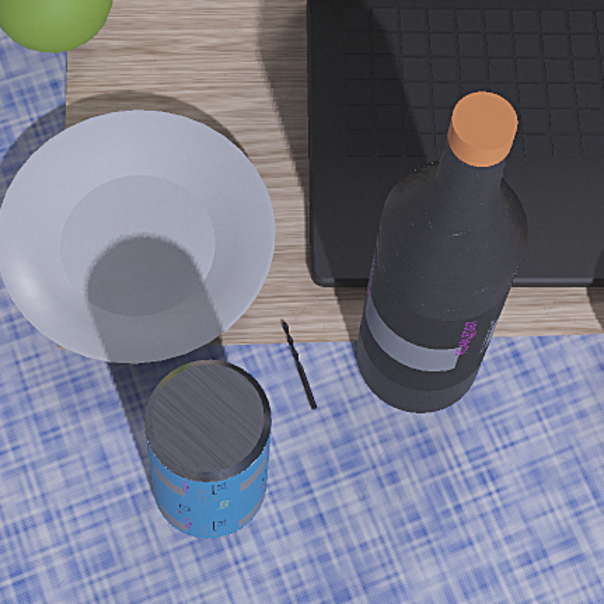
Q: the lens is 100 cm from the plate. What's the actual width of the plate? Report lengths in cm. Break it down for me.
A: Distance: about 100.0 cm (from the question)
Opposite edges: (40, 331), (229, 142)
Size in pixels = sqrt((229 - 40)^2 + (331 - 142)^2) = 267 px
Focal length: about 1690 px
Real size = distance * size in pixels / focal length = 100.0 * 267 / 1690 = 15.8 cm
